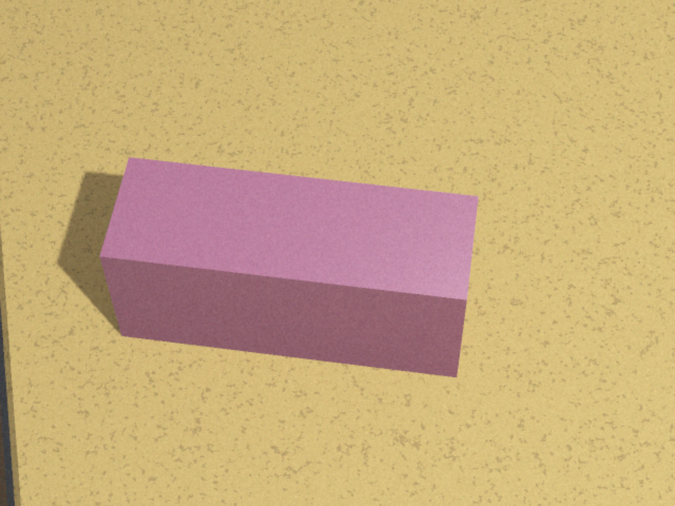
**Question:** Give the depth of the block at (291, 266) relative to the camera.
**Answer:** About 35.6 centimeters.

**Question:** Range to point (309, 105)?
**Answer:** About 44 centimeters.

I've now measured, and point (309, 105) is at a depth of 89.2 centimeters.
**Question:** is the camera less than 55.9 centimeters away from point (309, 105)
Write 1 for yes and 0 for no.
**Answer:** 0

